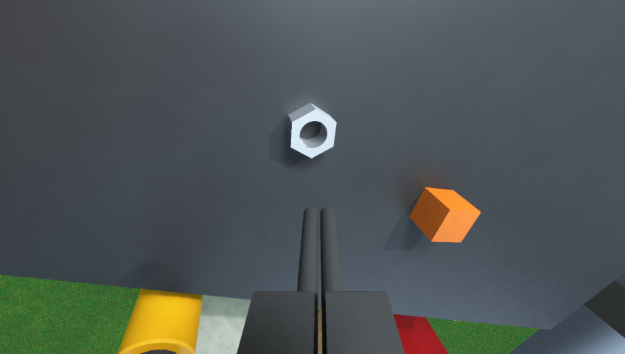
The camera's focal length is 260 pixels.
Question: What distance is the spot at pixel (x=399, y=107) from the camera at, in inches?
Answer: 9.9 inches

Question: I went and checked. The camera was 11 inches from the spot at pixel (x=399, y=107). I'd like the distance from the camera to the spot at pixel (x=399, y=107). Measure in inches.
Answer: 11 inches

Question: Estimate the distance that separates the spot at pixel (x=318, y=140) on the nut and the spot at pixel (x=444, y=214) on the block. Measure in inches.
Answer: 7.1 inches

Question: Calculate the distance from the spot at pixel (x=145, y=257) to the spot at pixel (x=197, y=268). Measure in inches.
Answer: 2.3 inches

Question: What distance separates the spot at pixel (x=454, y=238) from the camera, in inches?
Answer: 13.3 inches

